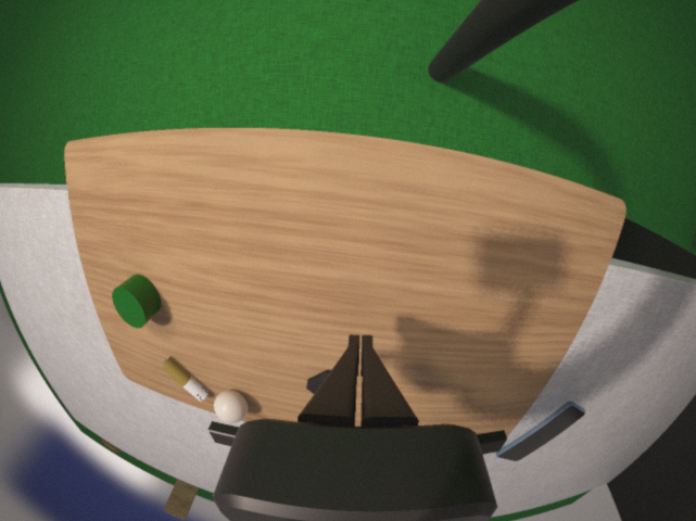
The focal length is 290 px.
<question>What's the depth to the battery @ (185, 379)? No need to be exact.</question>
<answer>29 cm</answer>
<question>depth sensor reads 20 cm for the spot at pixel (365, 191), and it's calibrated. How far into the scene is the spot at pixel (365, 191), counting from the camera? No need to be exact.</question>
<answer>20 cm</answer>
